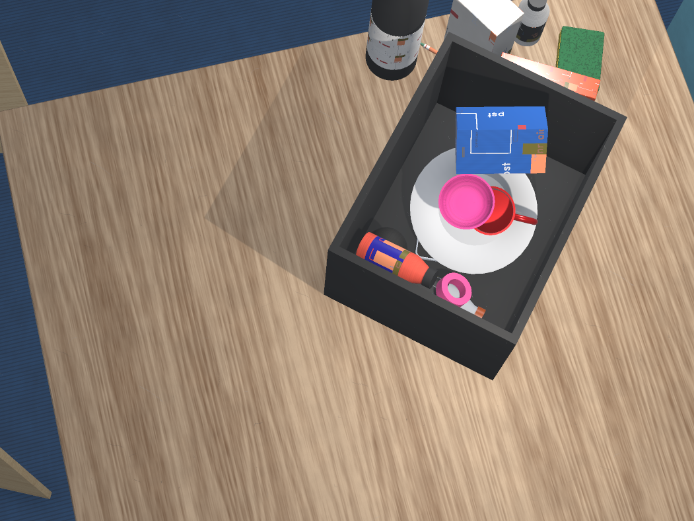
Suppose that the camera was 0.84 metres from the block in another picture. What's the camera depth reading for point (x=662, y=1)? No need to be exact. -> Around 3.1 metres.
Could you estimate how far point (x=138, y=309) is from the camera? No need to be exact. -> Around 2.1 metres.
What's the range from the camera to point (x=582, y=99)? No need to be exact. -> Around 2 metres.
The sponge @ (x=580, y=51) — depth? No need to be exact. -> Around 2.2 metres.
